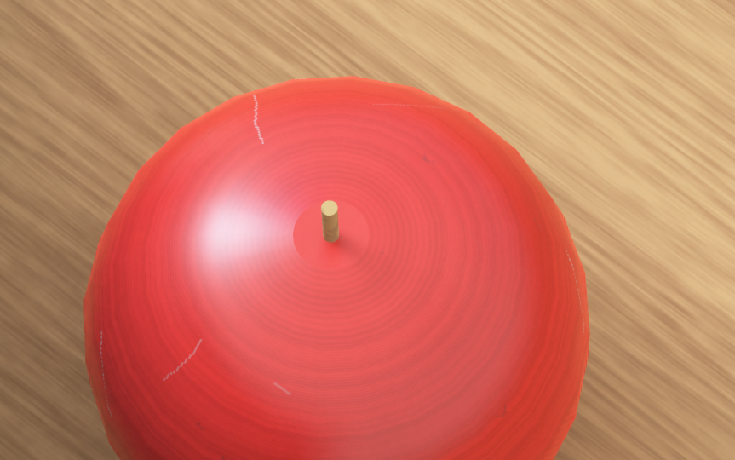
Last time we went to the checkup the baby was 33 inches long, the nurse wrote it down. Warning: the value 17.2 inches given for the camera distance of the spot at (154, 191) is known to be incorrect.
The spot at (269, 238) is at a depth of 25.6 inches.
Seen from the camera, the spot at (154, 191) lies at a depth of 26.2 inches.
